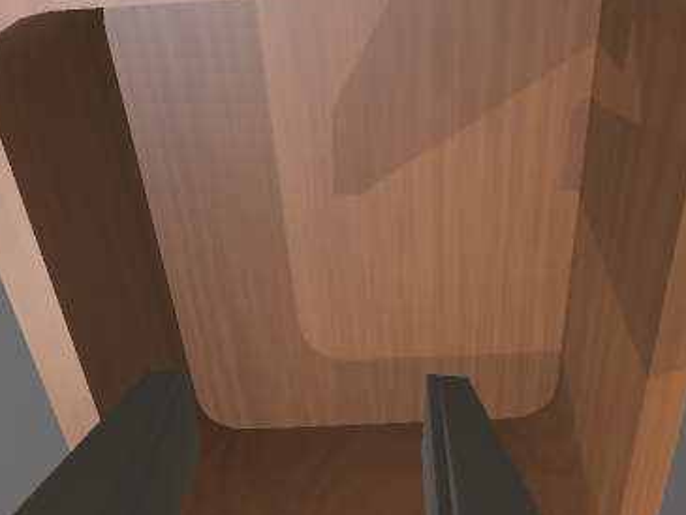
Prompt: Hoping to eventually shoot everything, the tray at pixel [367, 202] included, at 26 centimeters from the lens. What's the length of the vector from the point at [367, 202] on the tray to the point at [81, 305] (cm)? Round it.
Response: roughly 6 centimeters

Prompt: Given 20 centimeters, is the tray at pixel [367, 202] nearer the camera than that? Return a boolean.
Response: true

